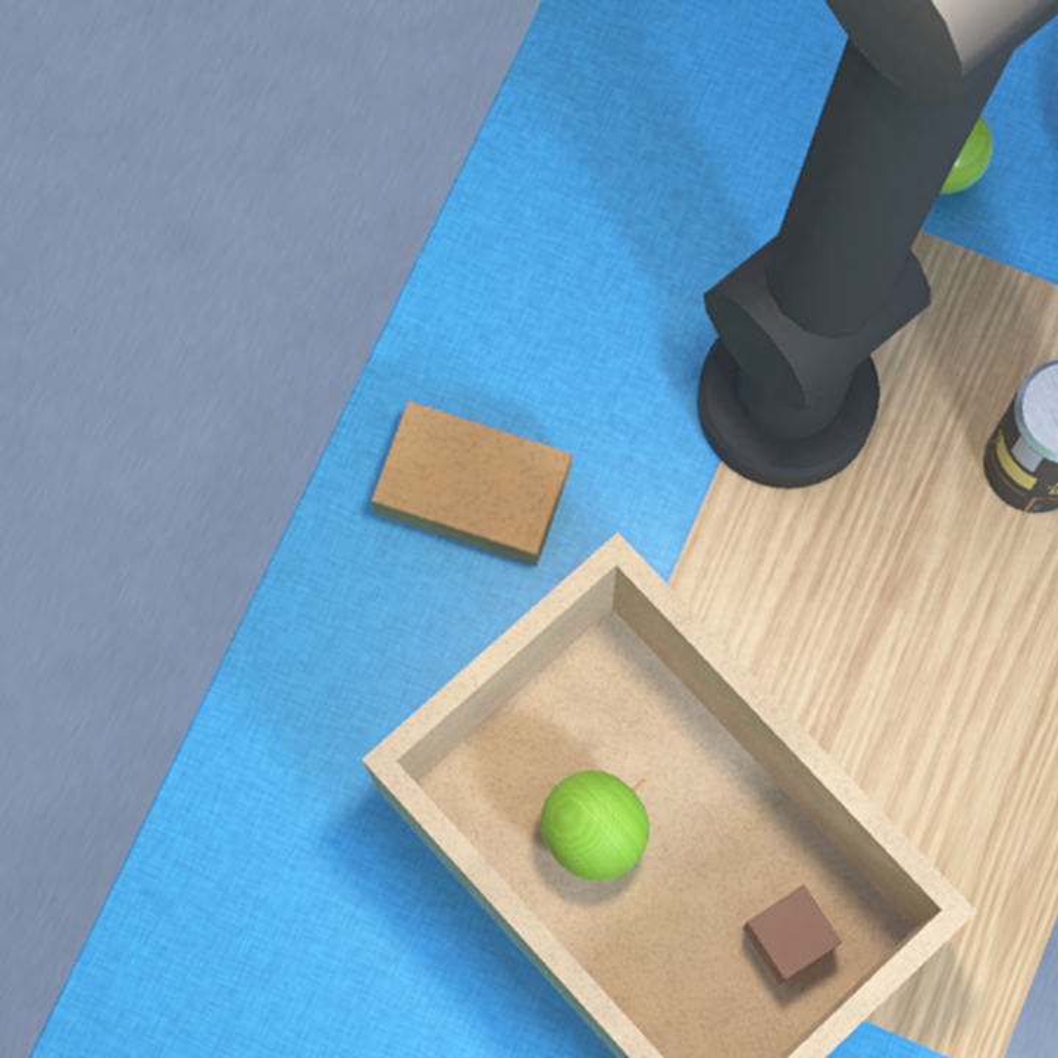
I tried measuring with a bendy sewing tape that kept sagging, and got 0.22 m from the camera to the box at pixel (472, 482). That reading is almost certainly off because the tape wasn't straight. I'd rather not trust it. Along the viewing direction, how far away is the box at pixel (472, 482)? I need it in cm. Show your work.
Real size: about 11.3 cm
Edge pixels: (388, 455), (556, 511)
Size in pixels = sqrt((556 - 388)^2 + (511 - 455)^2) = 177 px
Focal length: about 2440 px
Depth = focal length * real size / size in pixels = 2440 * 11.3 / 177 = 155.8 cm
